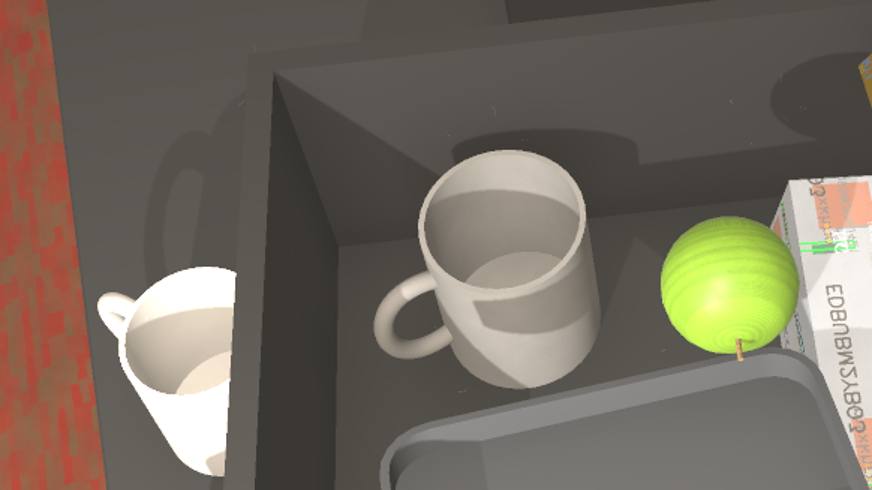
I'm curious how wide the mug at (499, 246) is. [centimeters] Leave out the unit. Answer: 9
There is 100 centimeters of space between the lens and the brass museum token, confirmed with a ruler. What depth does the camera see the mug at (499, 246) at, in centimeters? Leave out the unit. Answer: 96
